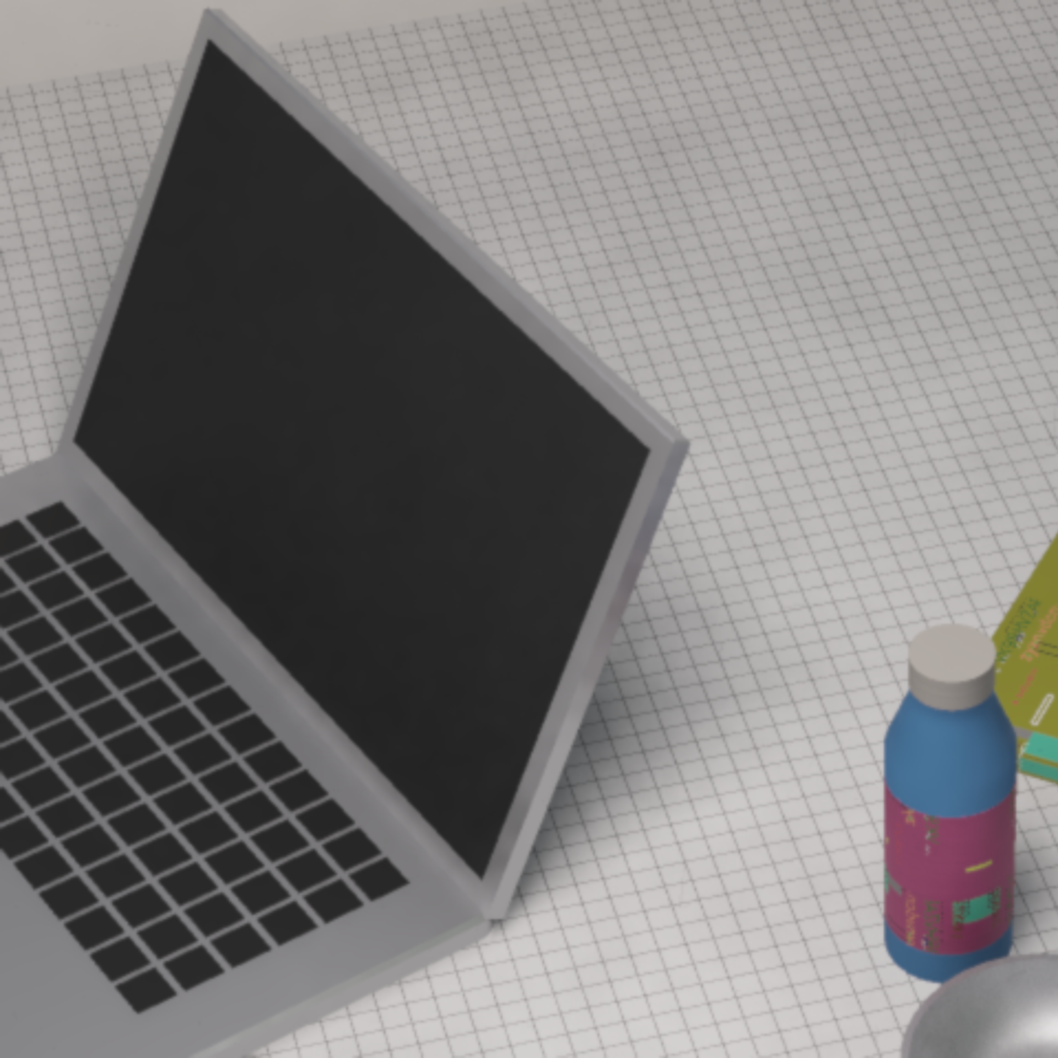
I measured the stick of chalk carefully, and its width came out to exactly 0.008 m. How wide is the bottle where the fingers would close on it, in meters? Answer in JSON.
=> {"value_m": 0.05}
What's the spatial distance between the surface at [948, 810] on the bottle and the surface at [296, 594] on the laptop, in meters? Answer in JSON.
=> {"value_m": 0.29}
